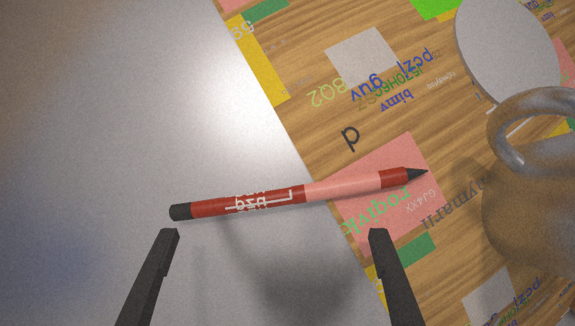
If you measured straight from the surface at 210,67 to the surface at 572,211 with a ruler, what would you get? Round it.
~0.2 m

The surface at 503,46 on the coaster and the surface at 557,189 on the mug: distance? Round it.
~0.11 m

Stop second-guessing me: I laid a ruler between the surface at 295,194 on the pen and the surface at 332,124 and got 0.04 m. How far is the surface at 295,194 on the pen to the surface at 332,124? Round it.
0.04 m

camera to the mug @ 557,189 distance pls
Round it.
~0.07 m

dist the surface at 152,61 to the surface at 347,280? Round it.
~0.17 m

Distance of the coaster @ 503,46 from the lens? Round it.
~0.13 m

